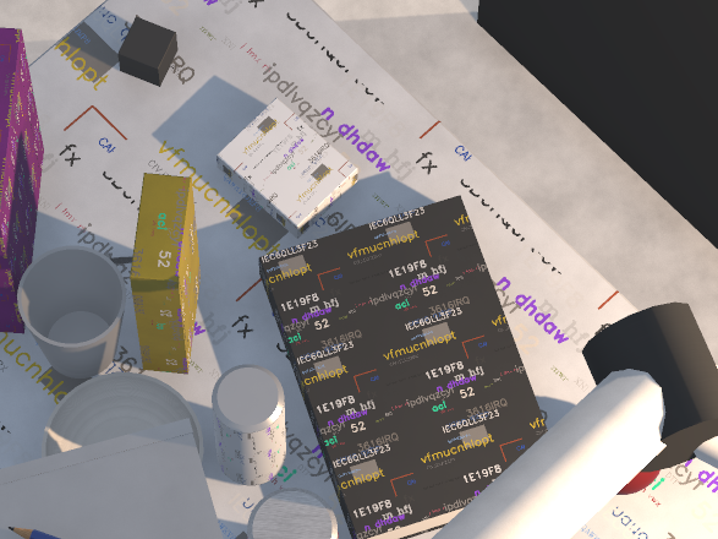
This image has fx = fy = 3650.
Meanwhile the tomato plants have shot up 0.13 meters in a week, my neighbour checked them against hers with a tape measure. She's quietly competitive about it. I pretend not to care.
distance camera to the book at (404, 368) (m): 2.8
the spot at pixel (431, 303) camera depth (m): 2.8
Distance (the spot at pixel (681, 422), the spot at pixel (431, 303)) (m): 0.5
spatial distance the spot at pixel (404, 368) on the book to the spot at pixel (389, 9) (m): 1
